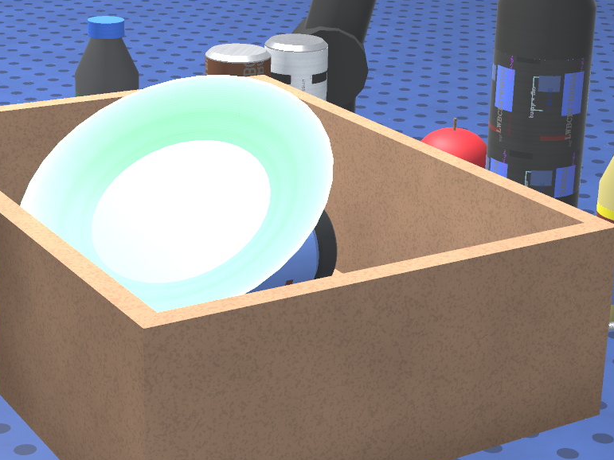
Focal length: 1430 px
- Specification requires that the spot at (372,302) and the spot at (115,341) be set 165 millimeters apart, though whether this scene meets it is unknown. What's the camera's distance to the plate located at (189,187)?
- Its depth is about 952 millimeters.
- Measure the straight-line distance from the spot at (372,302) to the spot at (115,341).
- Roughly 133 millimeters.
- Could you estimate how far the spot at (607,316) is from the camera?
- Around 832 millimeters.
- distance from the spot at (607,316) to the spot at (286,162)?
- 236 millimeters or so.
